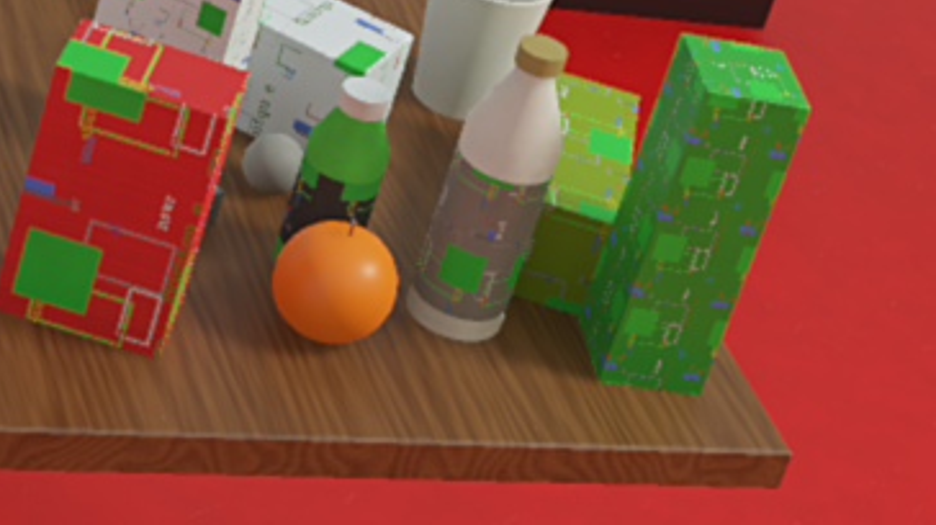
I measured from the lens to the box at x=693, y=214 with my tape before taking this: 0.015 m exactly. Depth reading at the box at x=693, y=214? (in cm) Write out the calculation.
0.015 m can't be right, so I'll go by the picture.
Real size ≈ 22.6 cm
Edge pixels: (631, 385), (754, 46)
Apparent size = √((754 - 631)² + (385 - 46)²) = 361 px
Focal length ≈ 3060 px
Depth = focal length × real size / apparent size = 3060 × 22.6 / 361 = 191.6 cm
